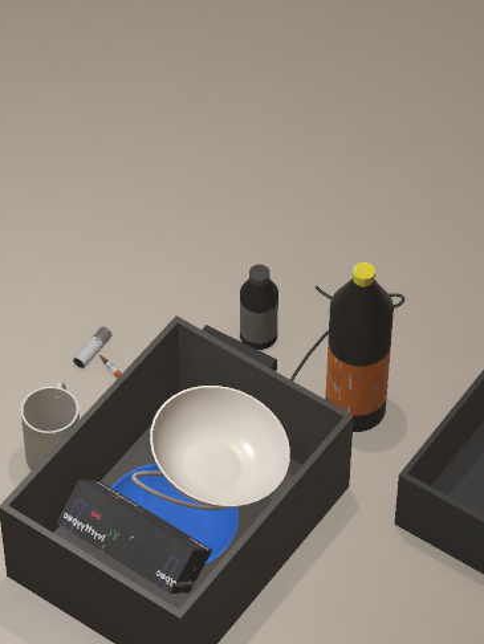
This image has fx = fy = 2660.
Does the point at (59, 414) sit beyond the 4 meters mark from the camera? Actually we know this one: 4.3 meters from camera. Yes.
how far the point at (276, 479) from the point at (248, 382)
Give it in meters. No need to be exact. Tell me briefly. 0.2 meters
